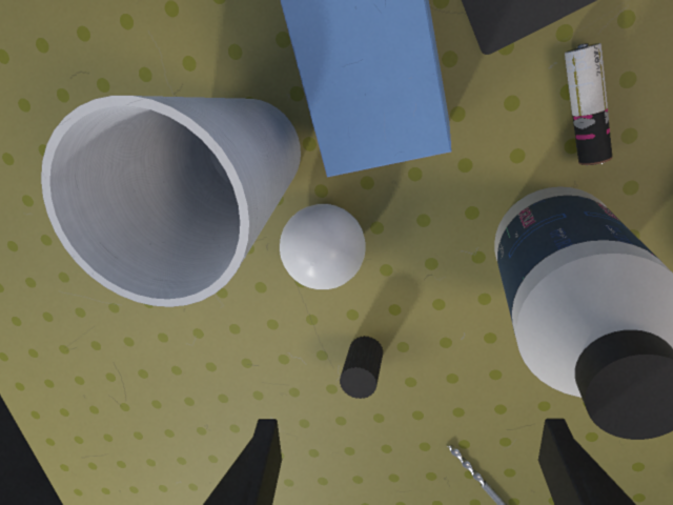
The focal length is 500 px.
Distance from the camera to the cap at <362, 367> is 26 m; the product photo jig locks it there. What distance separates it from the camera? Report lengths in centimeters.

Roughly 26 cm. The 26 m figure must have the wrong number or unit.

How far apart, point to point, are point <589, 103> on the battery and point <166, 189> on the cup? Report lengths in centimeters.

approximately 19 cm

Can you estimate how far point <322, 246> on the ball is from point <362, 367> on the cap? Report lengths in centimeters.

approximately 8 cm

